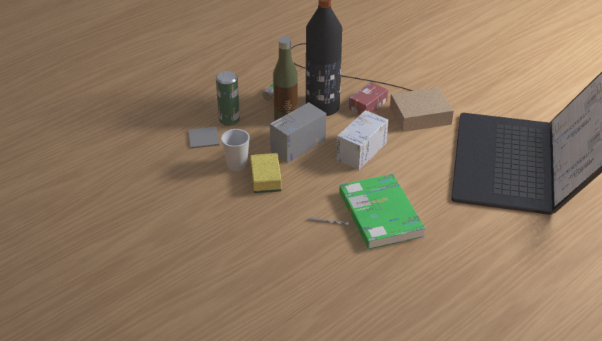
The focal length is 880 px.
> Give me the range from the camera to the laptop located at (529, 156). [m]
Approximately 2.08 m.
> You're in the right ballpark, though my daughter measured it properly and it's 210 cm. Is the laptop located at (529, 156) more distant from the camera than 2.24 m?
No
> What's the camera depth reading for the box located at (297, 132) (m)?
Depth: 2.07 m.
